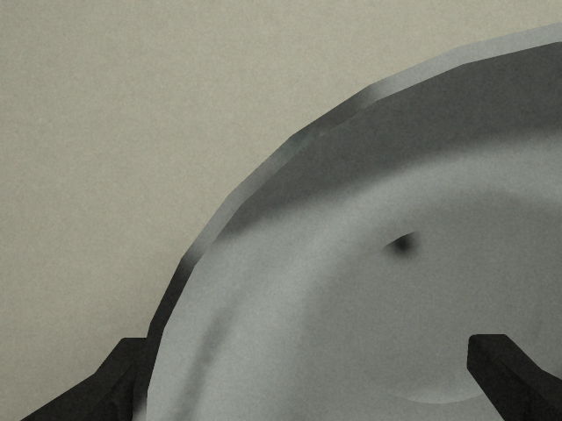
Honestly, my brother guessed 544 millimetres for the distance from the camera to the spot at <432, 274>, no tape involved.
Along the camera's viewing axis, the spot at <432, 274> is 151 millimetres out.
